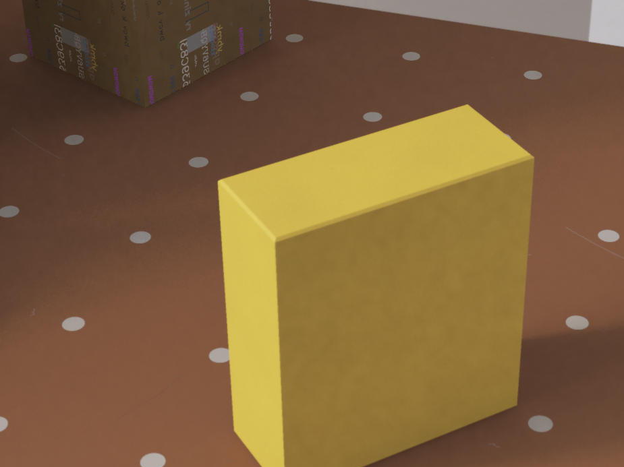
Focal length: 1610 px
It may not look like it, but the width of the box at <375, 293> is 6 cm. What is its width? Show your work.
True span ≈ 6.0 cm (your figure)
Answer: 6.0 cm
